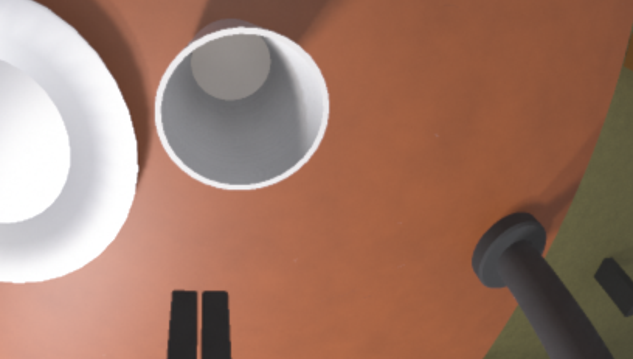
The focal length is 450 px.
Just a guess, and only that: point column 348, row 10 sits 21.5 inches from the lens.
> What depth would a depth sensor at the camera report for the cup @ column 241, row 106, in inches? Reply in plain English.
Somewhere near 12.1 inches.
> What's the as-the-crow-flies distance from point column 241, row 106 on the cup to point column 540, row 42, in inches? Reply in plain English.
~10.5 inches
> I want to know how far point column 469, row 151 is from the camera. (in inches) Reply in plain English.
15.4 inches from the camera.
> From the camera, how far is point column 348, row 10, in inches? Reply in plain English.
Maybe 12 inches.
